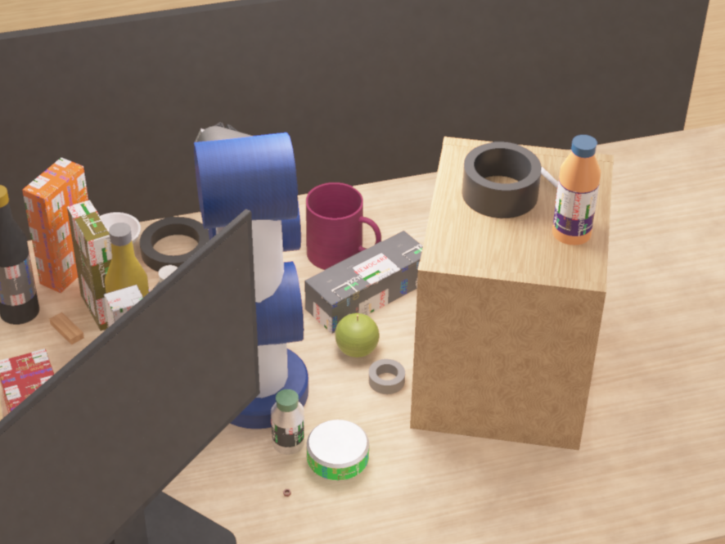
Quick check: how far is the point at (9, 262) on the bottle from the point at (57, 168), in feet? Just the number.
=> 0.5
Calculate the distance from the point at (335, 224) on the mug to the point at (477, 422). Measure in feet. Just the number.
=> 1.3
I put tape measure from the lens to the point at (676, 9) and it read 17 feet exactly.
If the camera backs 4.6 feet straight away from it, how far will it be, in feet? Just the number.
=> 21.6
